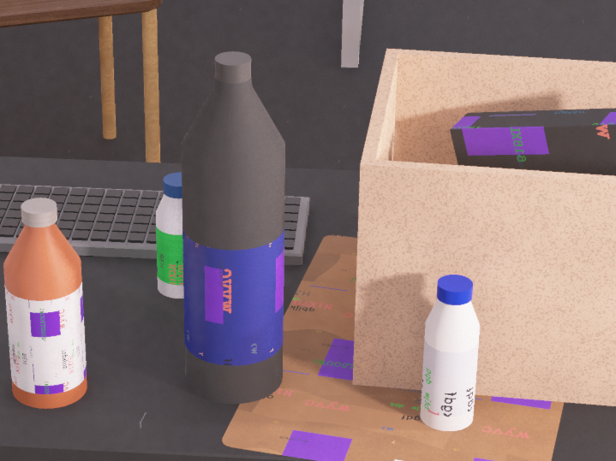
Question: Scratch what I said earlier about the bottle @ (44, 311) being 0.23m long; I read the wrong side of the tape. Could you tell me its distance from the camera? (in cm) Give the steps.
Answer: True size ≈ 19.0 cm
Edges: (38, 197), (49, 408)
Apparent size = sqrt((49 - 38)^2 + (408 - 197)^2) = 211 px
Focal length ≈ 1820 px
Distance = focal length * true size / apparent size = 1820 * 19.0 / 211 = 163.9 cm
